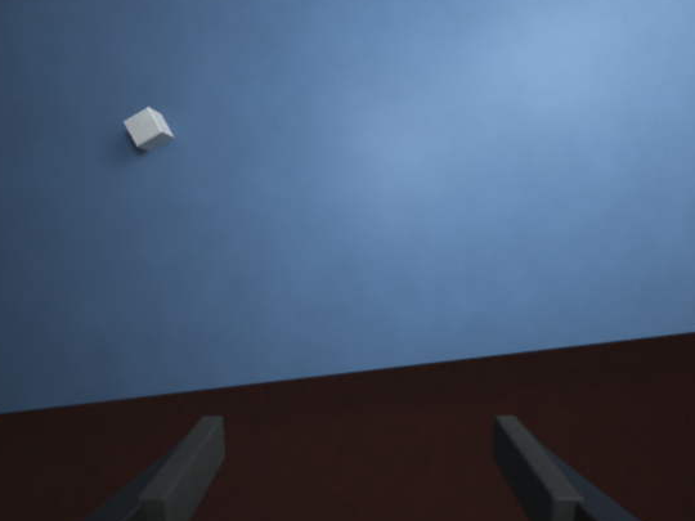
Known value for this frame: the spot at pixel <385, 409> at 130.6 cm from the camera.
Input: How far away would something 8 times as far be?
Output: 1044.8 cm
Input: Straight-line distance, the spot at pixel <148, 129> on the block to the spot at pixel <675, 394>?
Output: around 181 cm
